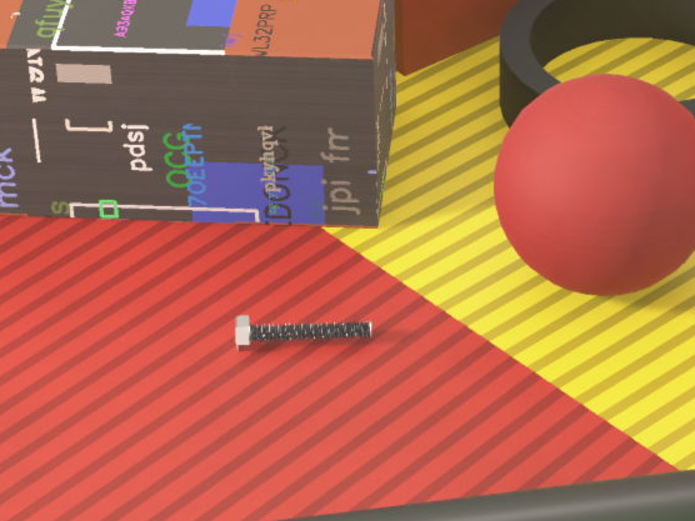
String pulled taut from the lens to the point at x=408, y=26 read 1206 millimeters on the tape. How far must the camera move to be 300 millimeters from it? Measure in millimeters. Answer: 906 millimeters
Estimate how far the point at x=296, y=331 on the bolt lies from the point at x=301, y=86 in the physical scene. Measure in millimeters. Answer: Roughly 102 millimeters
